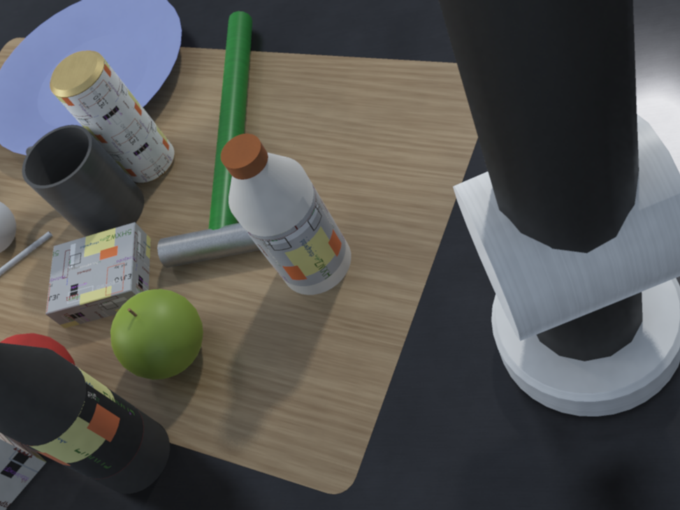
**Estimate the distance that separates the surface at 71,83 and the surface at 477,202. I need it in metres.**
0.414

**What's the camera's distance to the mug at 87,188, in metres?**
0.718

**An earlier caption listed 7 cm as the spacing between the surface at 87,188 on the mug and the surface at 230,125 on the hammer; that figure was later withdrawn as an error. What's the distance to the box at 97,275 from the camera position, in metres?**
0.715

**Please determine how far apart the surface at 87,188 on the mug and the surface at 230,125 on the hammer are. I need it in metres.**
0.143

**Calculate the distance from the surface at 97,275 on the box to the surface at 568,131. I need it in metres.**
0.491

